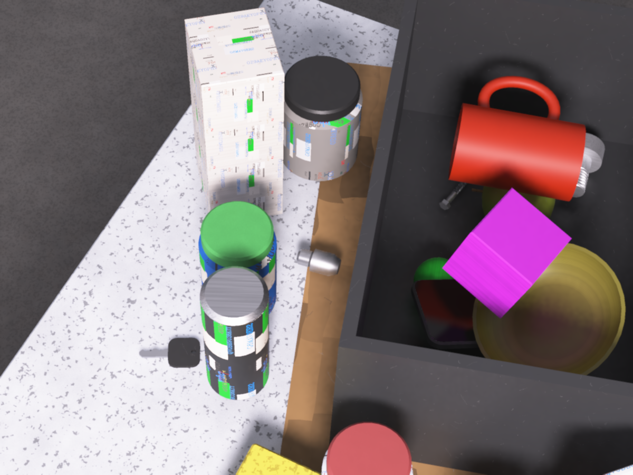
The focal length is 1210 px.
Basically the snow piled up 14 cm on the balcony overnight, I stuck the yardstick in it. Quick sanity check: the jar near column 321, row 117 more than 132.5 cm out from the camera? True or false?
False.
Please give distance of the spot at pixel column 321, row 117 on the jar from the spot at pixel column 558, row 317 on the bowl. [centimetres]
Approx. 27.1 cm.
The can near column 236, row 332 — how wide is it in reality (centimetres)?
Approx. 5.1 cm.
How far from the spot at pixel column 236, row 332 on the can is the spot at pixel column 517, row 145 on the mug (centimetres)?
Approx. 28.7 cm.
